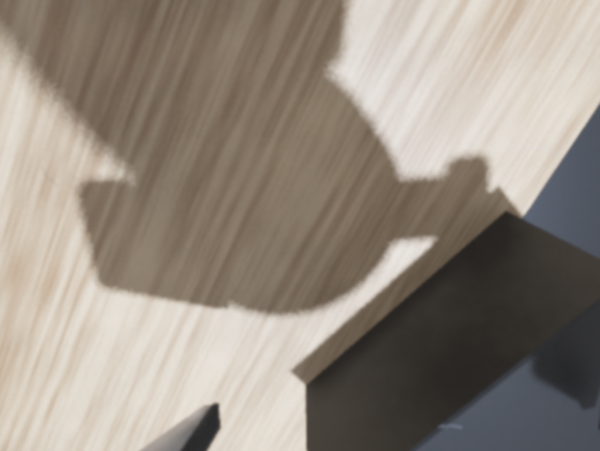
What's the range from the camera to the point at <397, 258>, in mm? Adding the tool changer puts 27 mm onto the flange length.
148 mm or so.
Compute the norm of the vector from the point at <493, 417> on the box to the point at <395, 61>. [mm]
I'd say 111 mm.
